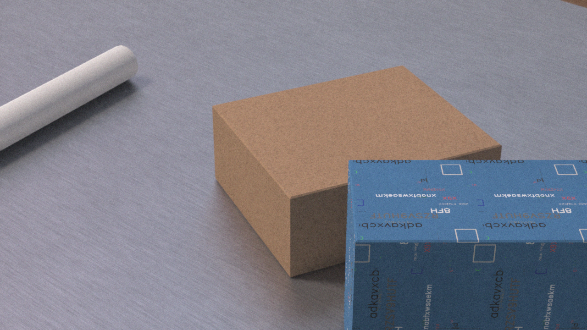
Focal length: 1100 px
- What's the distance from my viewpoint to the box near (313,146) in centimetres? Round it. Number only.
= 62
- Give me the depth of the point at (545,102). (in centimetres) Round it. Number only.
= 78
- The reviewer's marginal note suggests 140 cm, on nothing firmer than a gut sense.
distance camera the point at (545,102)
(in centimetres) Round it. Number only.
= 78
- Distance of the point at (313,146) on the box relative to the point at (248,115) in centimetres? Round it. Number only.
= 5
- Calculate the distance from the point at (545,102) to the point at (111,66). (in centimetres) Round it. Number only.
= 31
